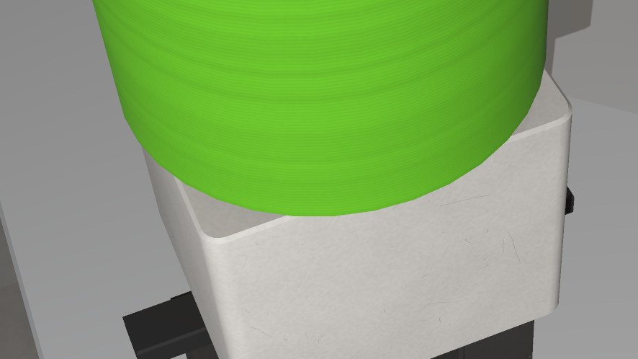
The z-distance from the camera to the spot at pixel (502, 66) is 224 mm.
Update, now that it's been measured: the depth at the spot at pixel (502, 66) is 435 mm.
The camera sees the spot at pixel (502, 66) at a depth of 435 mm.
